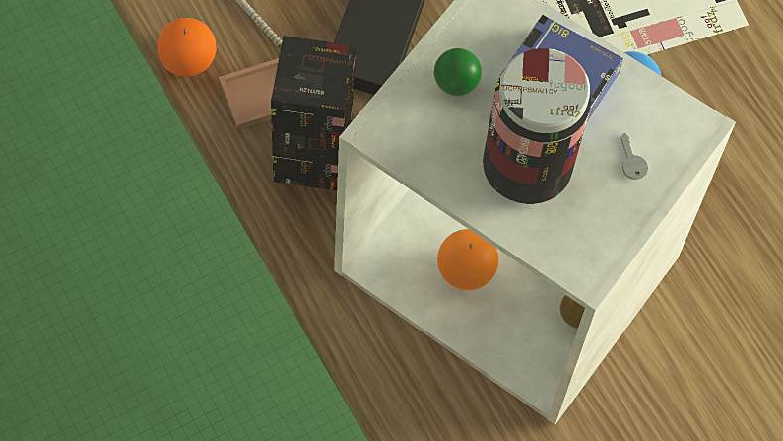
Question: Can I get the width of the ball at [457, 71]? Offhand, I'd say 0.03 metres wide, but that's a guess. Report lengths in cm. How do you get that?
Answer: Distance from the camera: about 176.5 cm
Opposite edges: (434, 72), (481, 72)
Apparent size = 481 - 434 = 47 px
Focal length: about 1980 px
Actual size = distance from the camera * apparent size / focal length = 176.5 * 47 / 1980 = 4.2 cm
